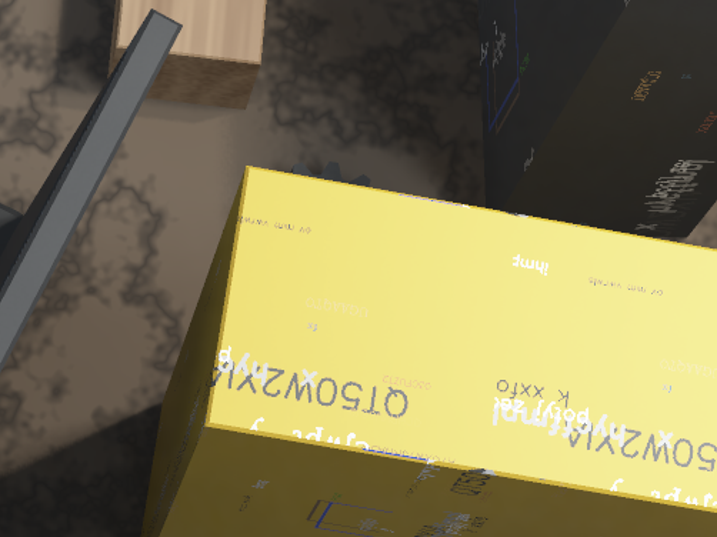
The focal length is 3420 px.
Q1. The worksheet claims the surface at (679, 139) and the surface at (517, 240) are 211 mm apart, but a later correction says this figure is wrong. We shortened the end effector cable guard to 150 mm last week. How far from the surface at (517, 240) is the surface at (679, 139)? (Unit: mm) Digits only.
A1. 156

